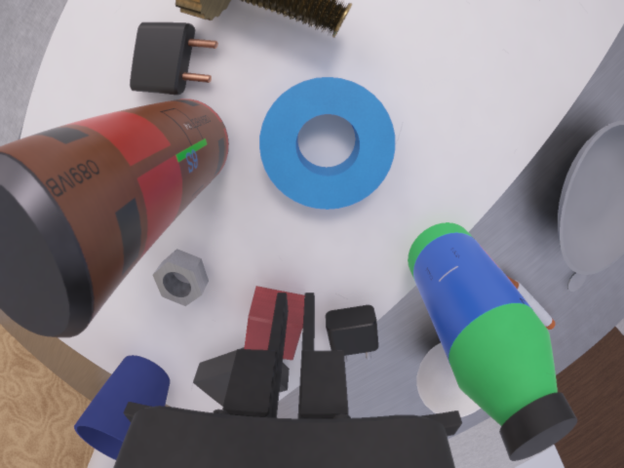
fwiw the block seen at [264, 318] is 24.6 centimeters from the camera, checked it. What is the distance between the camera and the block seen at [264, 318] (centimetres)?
24.6 centimeters
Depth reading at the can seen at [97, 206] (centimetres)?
about 7.8 centimeters
